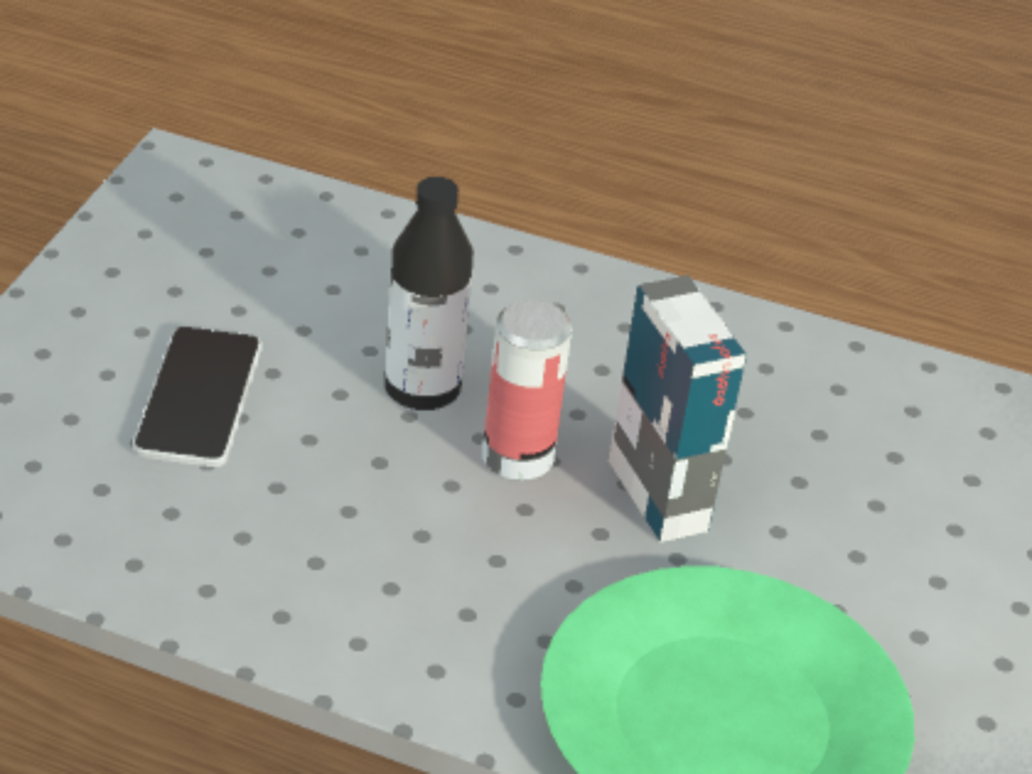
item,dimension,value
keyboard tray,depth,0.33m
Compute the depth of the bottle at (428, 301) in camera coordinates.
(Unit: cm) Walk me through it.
Actual span ≈ 5.6 cm
Opposite edges: (392, 291), (468, 296)
Apparent span = √((468 − 392)² + (296 − 291)²) = 76 px
Focal length ≈ 2100 px
Depth = focal length × actual span ÷ apparent span = 2100 × 5.6 ÷ 76 = 154.7 cm
